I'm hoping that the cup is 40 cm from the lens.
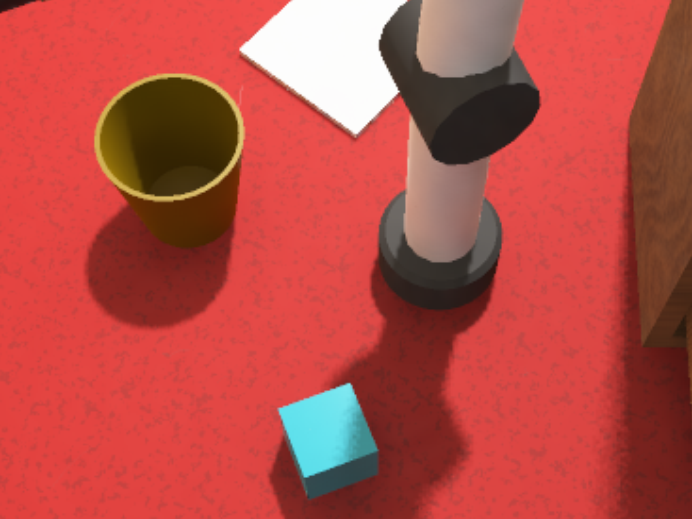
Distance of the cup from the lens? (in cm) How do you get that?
Actual size ≈ 8.5 cm
Edges: (125, 199), (238, 110)
Size in pixels = √((238 − 125)² + (199 − 110)²) = 144 px
Focal length ≈ 1130 px
Distance = focal length × actual size / size in pixels = 1130 × 8.5 / 144 = 66.7 cm
